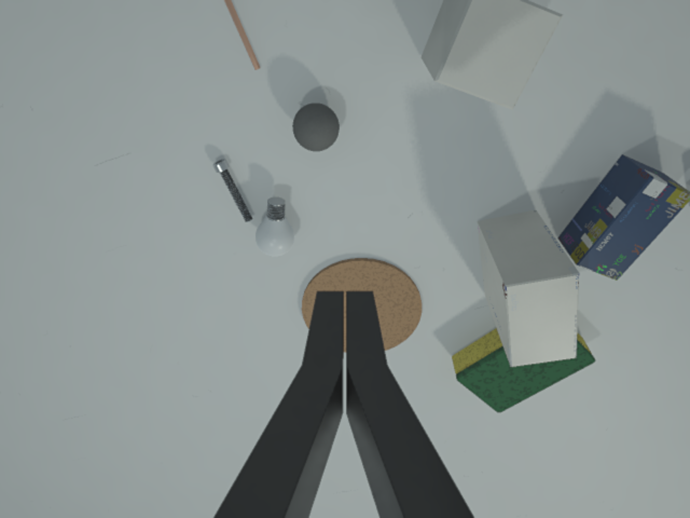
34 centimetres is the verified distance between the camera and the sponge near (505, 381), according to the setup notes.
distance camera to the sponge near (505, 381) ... 34 centimetres
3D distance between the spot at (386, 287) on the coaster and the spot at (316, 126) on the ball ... 13 centimetres
